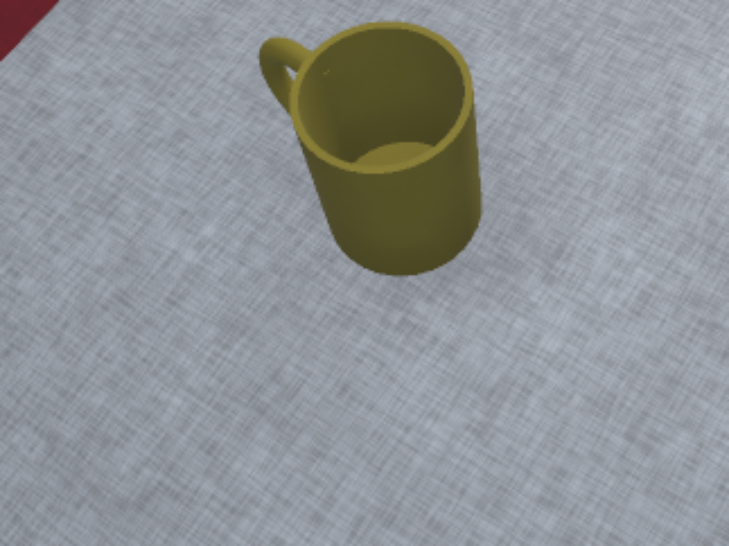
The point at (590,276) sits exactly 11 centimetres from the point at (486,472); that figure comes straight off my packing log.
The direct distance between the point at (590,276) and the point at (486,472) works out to 11 centimetres.
